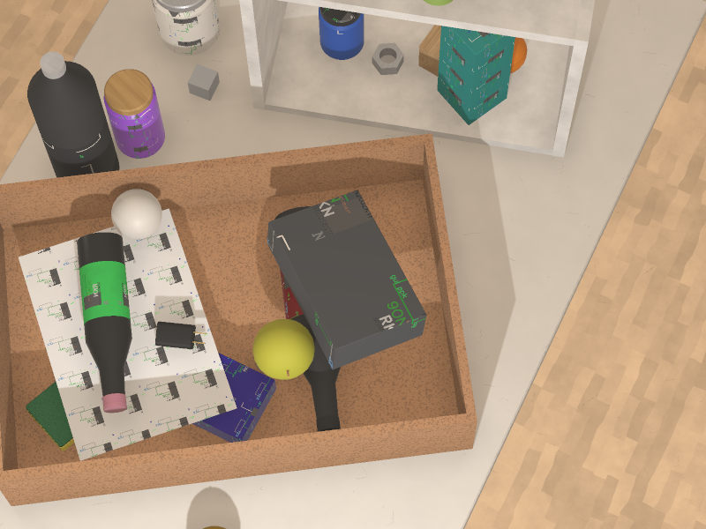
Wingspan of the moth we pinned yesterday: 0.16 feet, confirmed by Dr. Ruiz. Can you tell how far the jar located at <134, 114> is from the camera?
8.2 feet
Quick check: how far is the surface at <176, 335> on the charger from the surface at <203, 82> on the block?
1.3 feet
